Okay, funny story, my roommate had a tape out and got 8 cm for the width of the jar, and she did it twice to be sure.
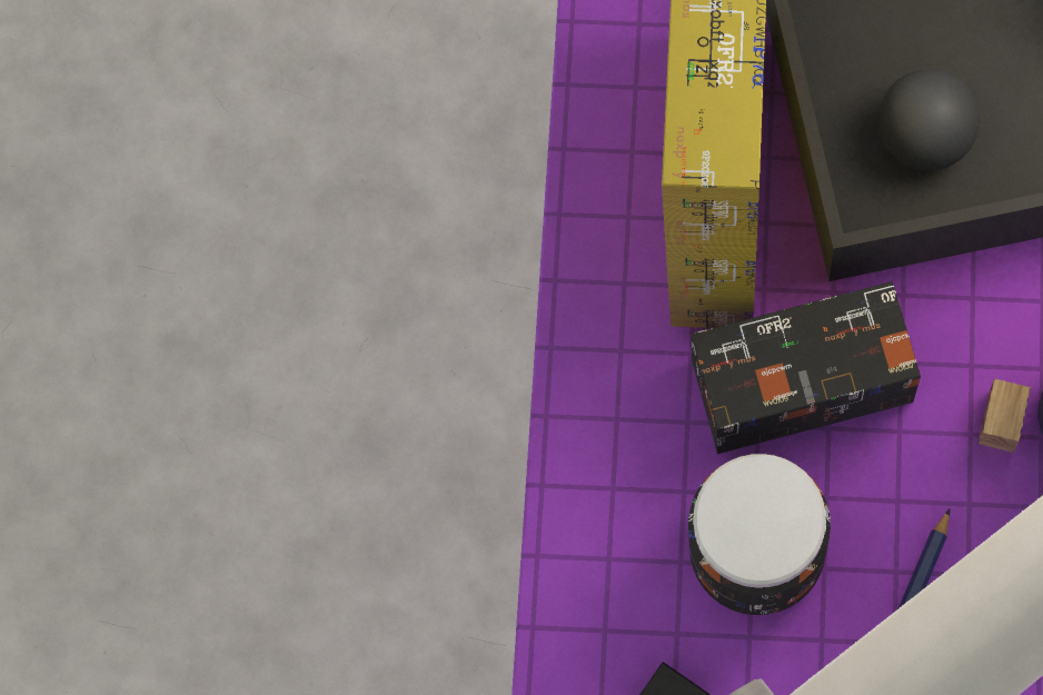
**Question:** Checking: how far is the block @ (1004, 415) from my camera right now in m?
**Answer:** 1.66 m

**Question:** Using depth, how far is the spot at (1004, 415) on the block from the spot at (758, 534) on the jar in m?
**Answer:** 0.18 m

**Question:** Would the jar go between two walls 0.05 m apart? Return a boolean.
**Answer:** false

